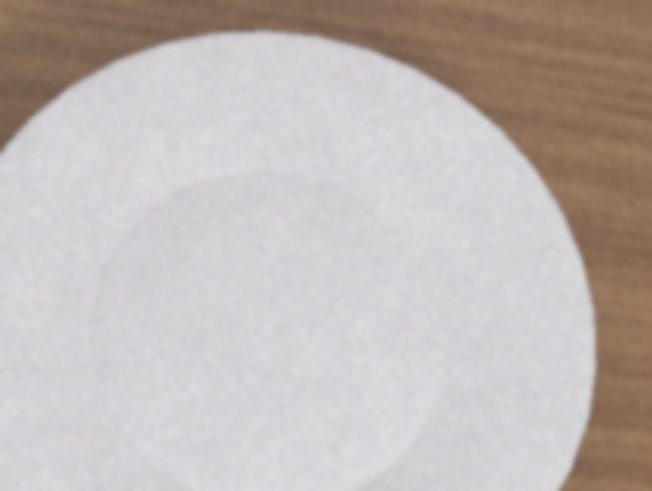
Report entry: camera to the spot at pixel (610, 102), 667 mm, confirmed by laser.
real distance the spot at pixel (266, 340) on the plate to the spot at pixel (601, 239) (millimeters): 170
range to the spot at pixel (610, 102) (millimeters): 667
